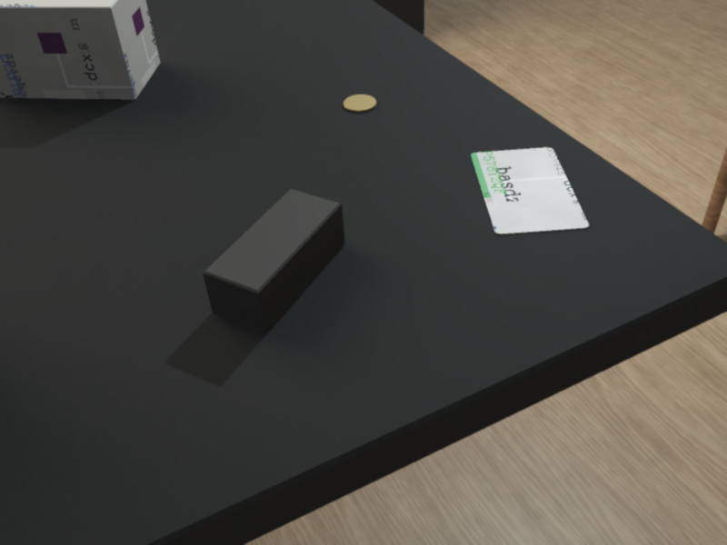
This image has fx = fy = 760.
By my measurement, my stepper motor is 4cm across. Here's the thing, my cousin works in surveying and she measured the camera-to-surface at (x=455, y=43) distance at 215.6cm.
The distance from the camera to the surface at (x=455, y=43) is 215.6cm.
